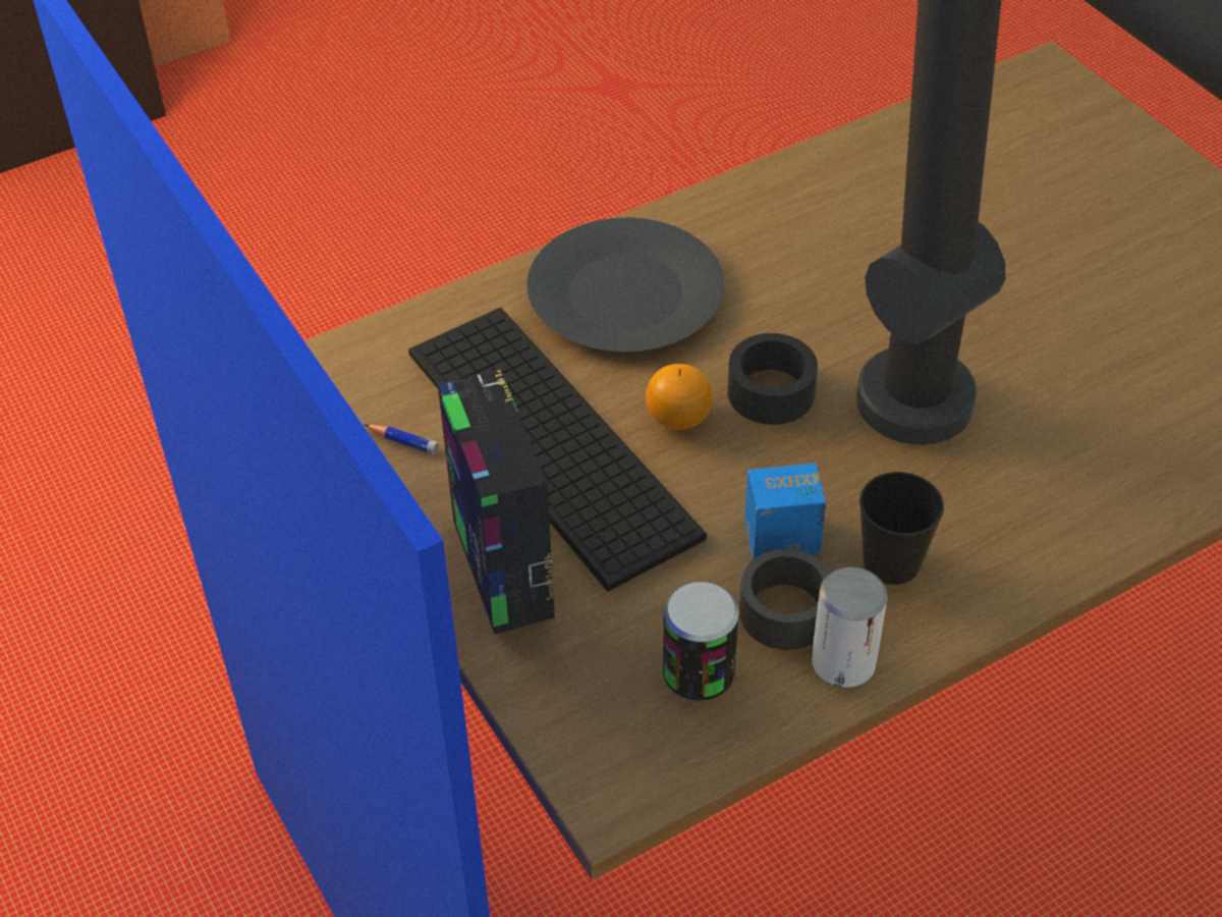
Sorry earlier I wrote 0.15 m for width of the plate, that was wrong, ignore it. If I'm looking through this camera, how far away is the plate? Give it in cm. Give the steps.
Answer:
Physical span ≈ 24.4 cm
Endpoints: (526, 284), (724, 284)
Apparent span = 724 - 526 = 198 px
Focal length ≈ 1820 px
Depth = focal length × physical span / apparent span = 1820 × 24.4 / 198 = 224.3 cm
